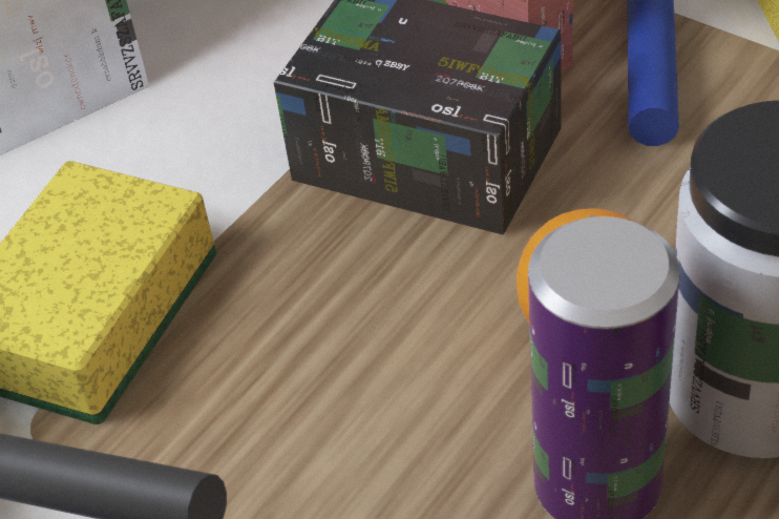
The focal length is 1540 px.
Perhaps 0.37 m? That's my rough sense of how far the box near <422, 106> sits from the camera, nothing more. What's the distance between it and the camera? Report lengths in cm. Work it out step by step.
True size ≈ 13.7 cm
Endpoints: (283, 68), (555, 138)
Size in pixels = sqrt((555 - 283)^2 + (138 - 68)^2) = 281 px
Depth = focal length * true size / size in pixels = 1540 * 13.7 / 281 = 75.1 cm
